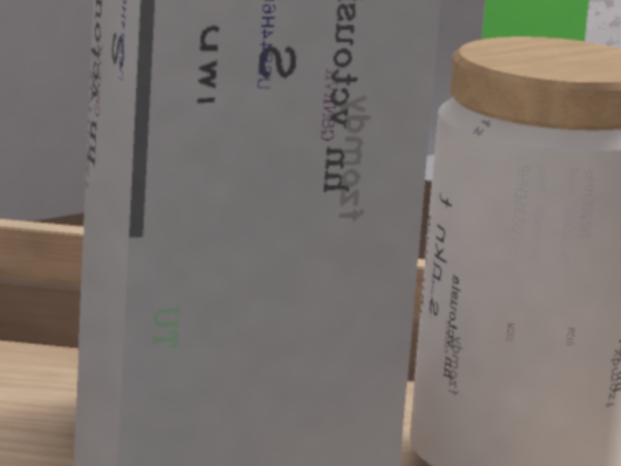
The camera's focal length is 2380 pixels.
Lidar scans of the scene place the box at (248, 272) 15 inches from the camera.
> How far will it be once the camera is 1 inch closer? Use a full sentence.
That comes to 14 inches.
